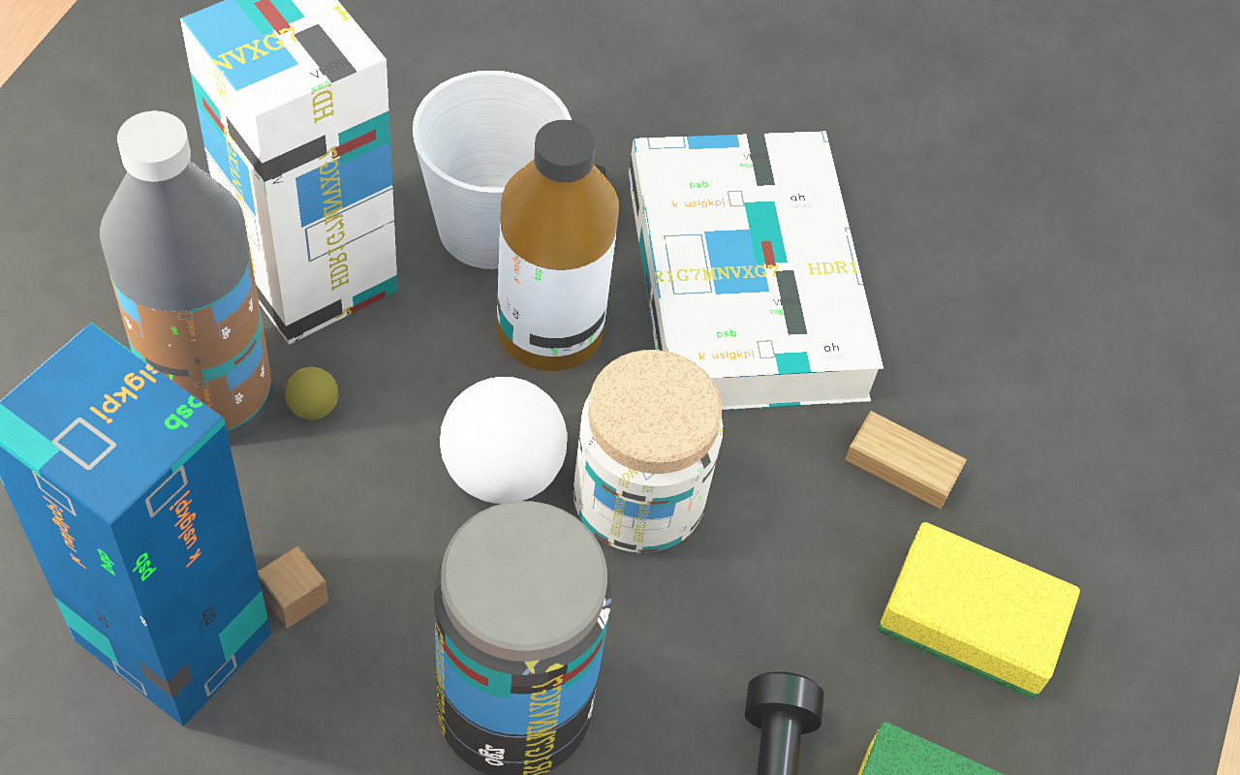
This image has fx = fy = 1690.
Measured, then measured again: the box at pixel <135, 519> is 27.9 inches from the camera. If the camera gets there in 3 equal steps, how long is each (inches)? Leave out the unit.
9.3
